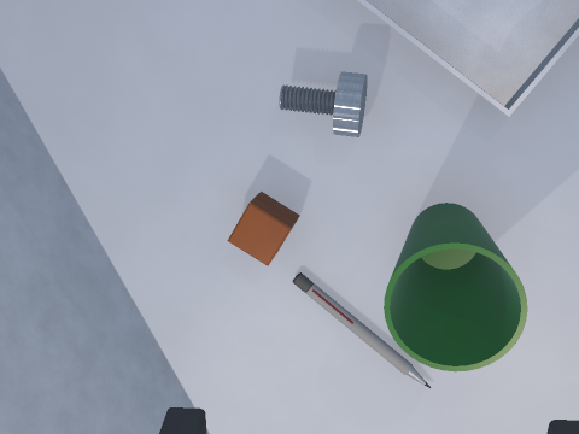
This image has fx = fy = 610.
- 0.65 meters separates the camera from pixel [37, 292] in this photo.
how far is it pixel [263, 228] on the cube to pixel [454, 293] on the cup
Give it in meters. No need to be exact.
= 0.1
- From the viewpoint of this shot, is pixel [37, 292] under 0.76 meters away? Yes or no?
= Yes
